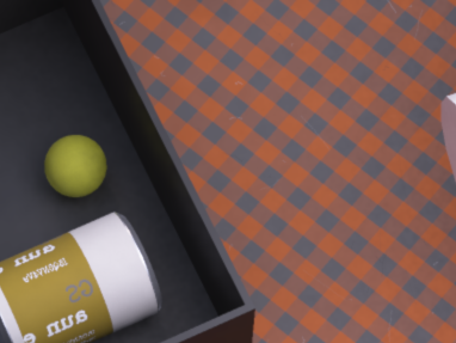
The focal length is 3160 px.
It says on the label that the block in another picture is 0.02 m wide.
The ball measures 0.04 m across.
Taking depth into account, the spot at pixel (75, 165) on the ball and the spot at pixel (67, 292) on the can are 0.11 m apart.
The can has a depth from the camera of 2.09 m.
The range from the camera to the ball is 2.15 m.
